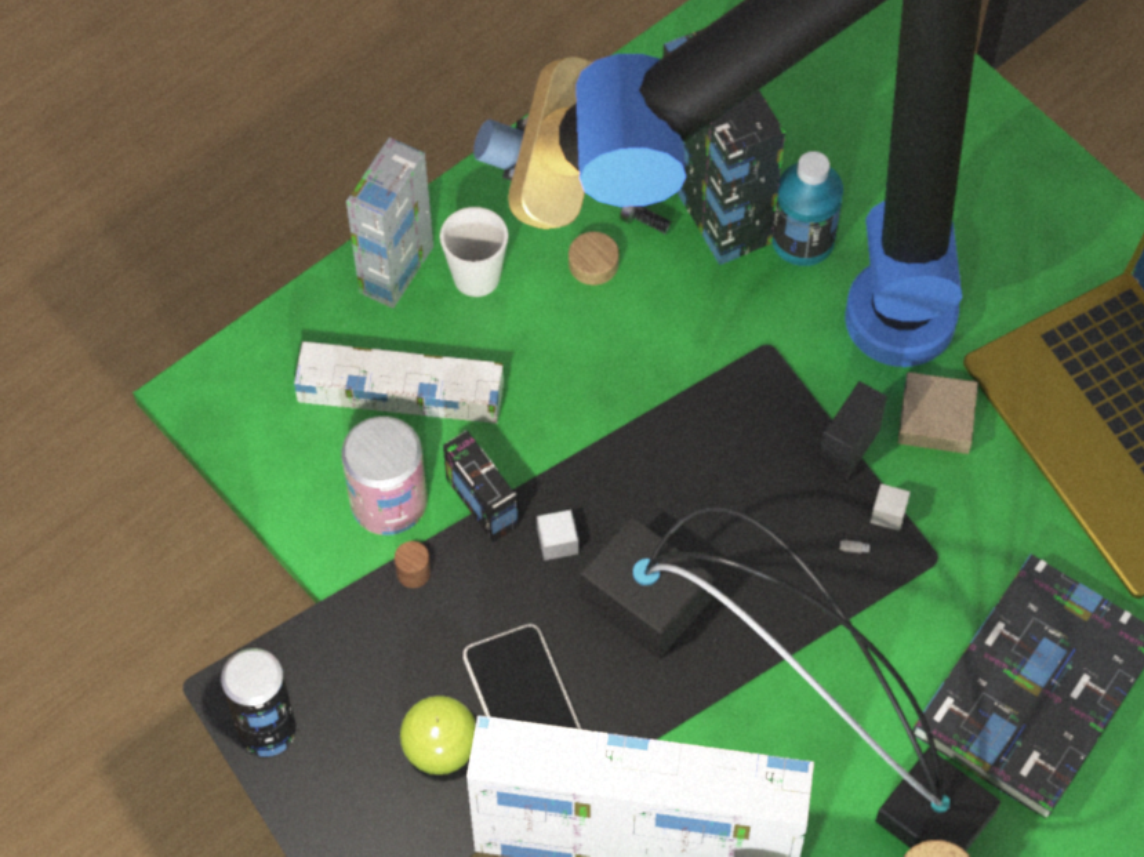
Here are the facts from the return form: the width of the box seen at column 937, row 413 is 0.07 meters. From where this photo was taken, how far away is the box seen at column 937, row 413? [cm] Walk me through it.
Physical size ≈ 7.0 cm (from the question)
Edge pixels: (902, 408), (973, 418)
Size in the image = sqrt((973 - 902)^2 + (418 - 408)^2) = 72 px
Focal length ≈ 2580 px
Distance from the camera = focal length * physical size / size in the image = 2580 * 7.0 / 72 = 250.8 cm
